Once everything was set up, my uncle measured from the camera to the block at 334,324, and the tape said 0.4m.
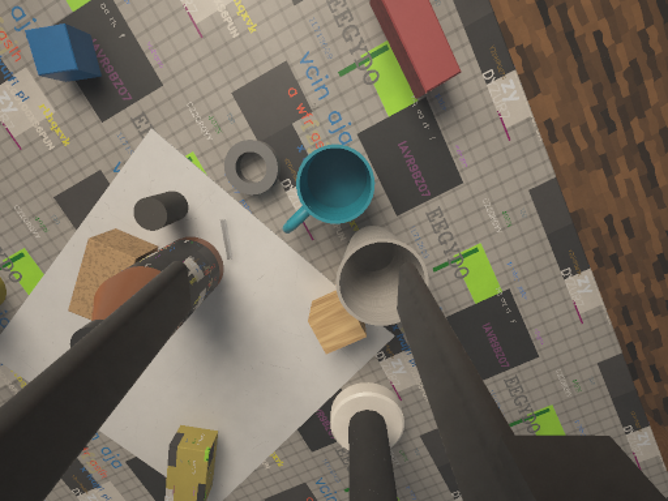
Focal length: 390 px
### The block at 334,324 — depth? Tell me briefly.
Relative to the camera, the block at 334,324 sits at a depth of 0.4m.

